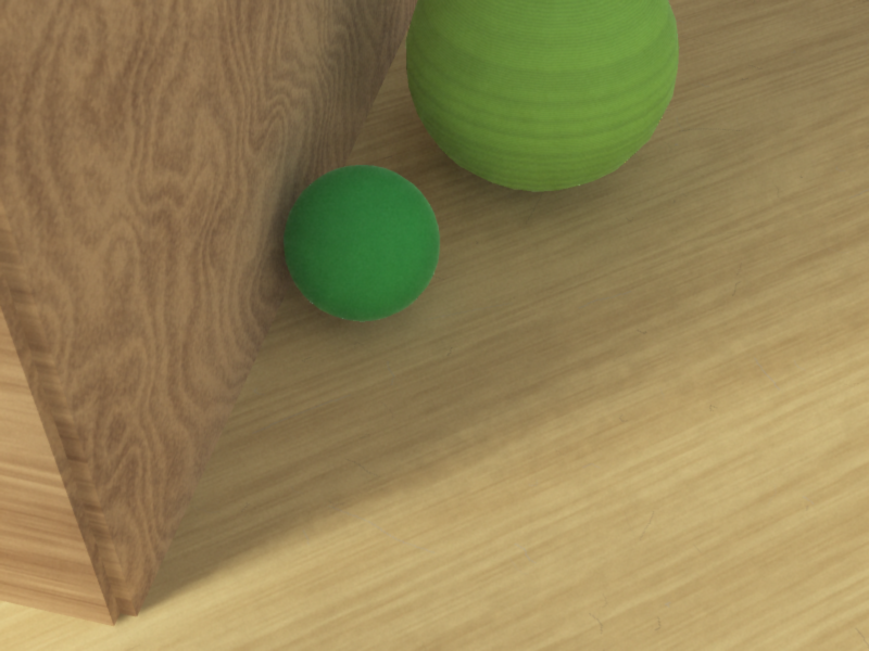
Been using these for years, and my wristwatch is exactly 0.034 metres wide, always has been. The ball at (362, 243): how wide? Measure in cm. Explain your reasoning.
Distance ~ 33.0 cm
Opposite edges: (284, 243), (439, 243)
Apparent span = 439 - 284 = 155 px
Focal length ~ 1240 px
Physical span = distance * apparent span / focal length = 33.0 * 155 / 1240 = 4.1 cm
